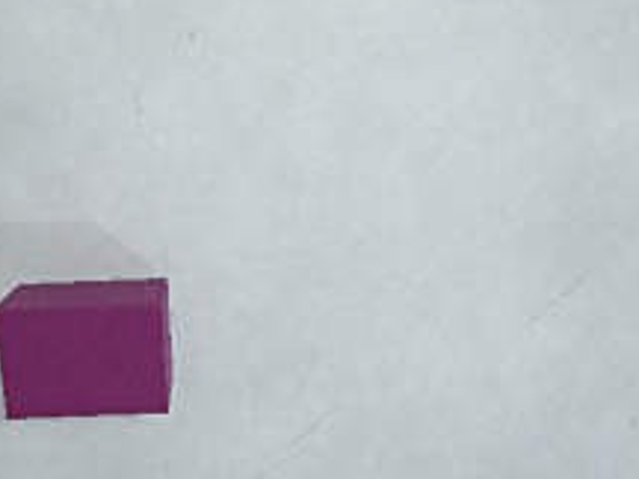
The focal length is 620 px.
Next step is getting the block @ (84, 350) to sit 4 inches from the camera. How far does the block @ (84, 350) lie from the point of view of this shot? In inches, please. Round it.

About 9 inches.

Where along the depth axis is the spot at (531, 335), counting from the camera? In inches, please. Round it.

About 11 inches.

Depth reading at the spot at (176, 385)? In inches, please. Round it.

About 10 inches.

